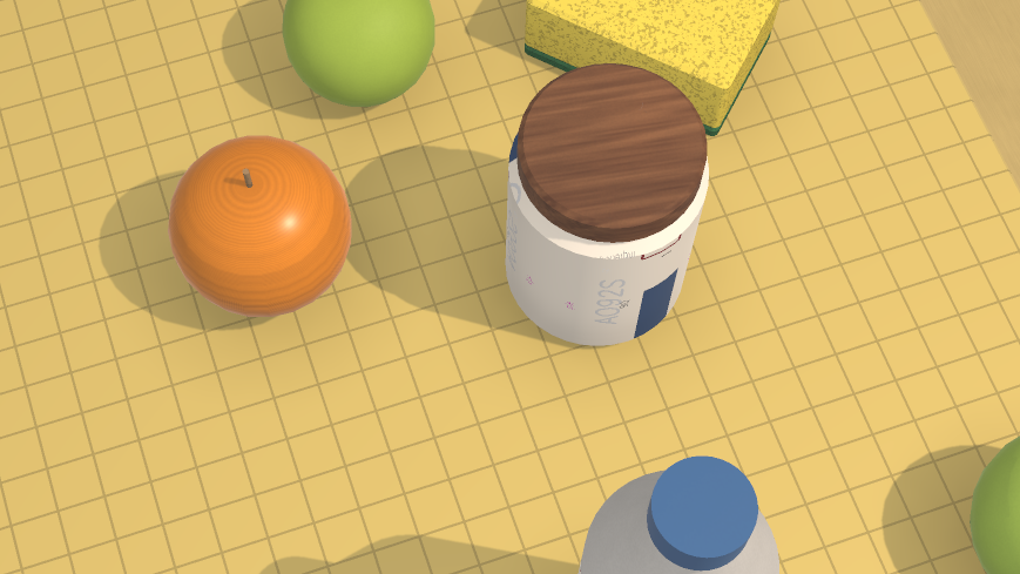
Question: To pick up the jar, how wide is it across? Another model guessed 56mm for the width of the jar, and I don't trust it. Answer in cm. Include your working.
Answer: Distance from the camera ≈ 59.1 cm
Edge pixels: (509, 180), (697, 227)
Size in the image = √((697 - 509)² + (227 - 180)²) = 194 px
Focal length ≈ 1590 px
Physical size = distance from the camera × size in the image / focal length = 59.1 × 194 / 1590 = 7.2 cm
